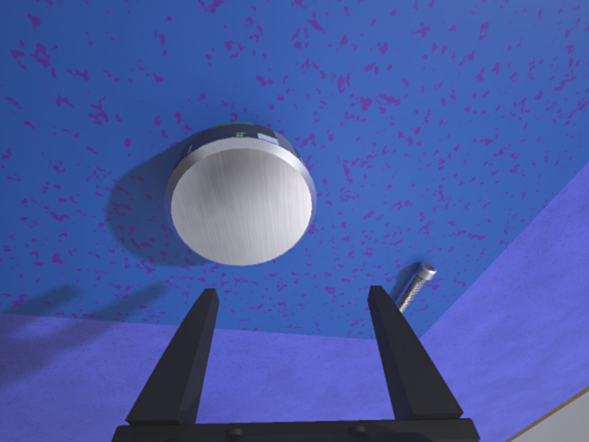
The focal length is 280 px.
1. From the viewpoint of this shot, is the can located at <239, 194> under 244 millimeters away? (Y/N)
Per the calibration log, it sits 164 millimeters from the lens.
Y
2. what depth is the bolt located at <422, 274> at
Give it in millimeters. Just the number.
277
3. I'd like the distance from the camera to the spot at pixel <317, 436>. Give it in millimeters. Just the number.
83
